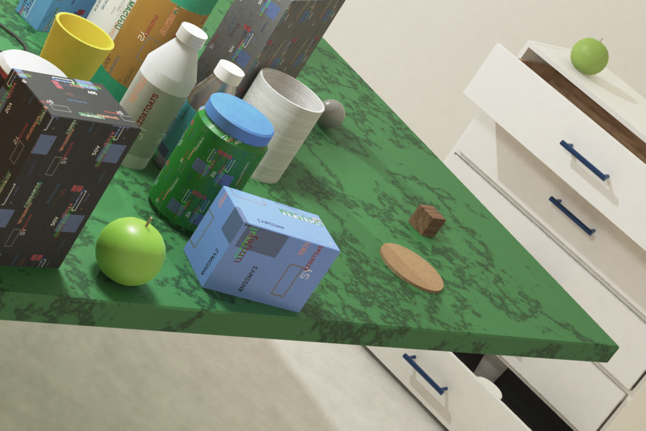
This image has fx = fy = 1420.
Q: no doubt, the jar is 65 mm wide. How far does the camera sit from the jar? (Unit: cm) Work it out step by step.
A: Real size = 6.5 cm (your figure)
Edges: (177, 143), (244, 185)
Size in the image = √((244 - 177)² + (185 - 143)²) = 79 px
Depth = focal length · real size / size in the image = 1420 · 6.5 / 79 = 116.8 cm
